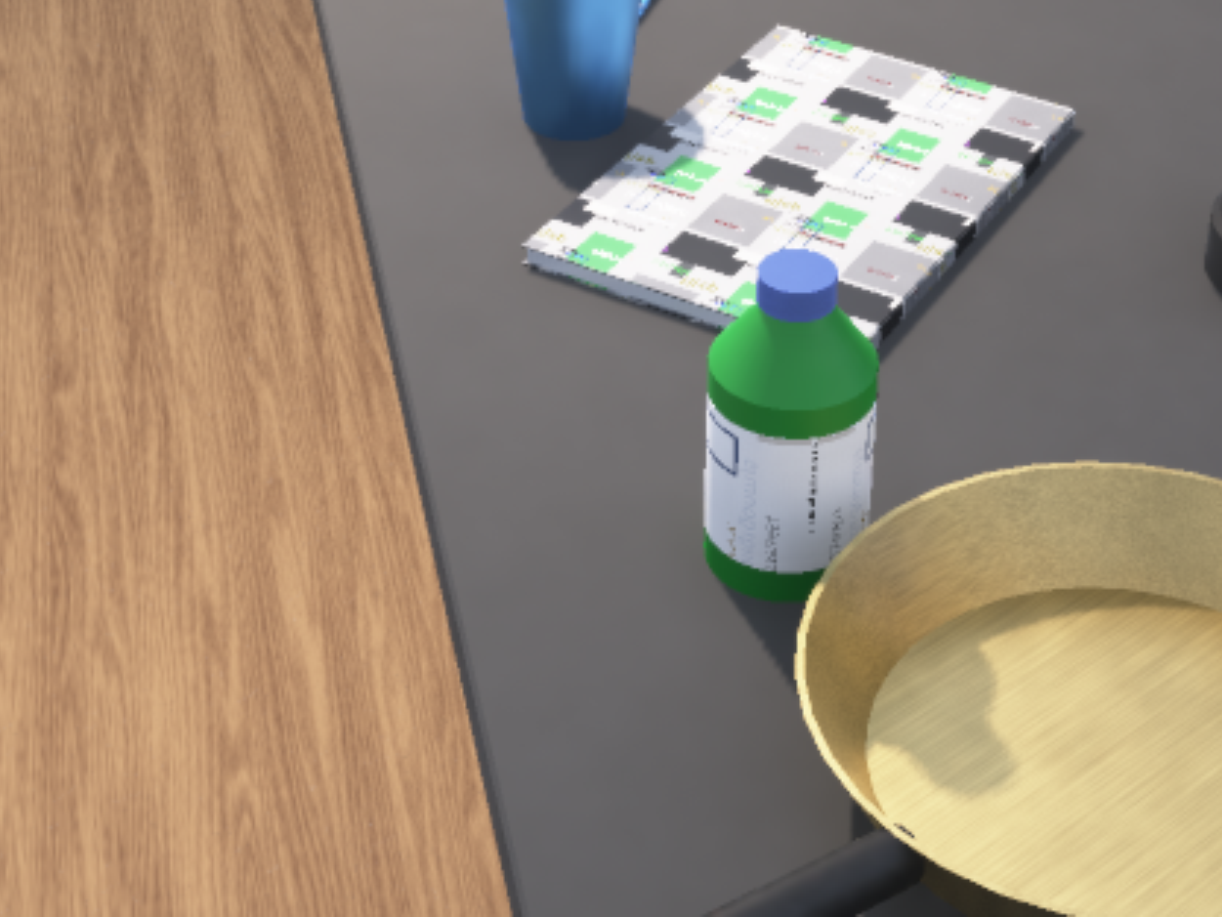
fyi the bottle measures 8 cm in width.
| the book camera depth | 165 cm |
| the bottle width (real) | 8 cm |
